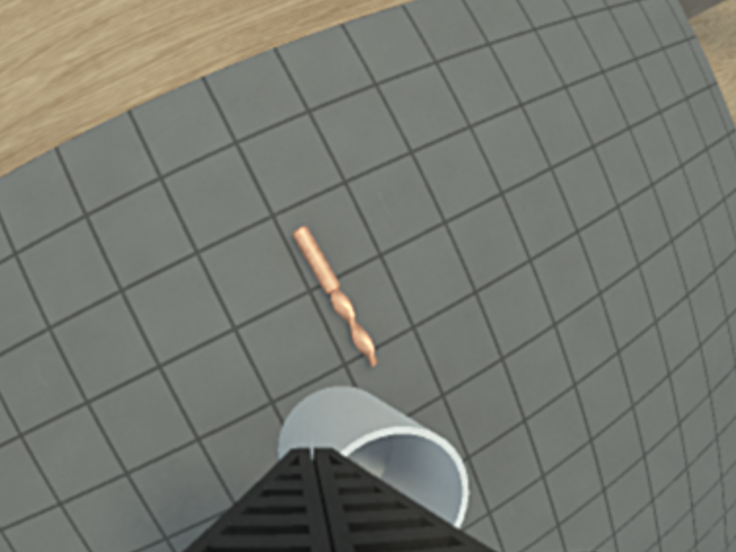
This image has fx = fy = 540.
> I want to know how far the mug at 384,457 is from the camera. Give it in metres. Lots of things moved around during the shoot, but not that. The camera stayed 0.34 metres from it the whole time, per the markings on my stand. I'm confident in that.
0.34 m
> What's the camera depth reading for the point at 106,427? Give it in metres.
0.291 m
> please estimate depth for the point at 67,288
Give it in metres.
0.287 m
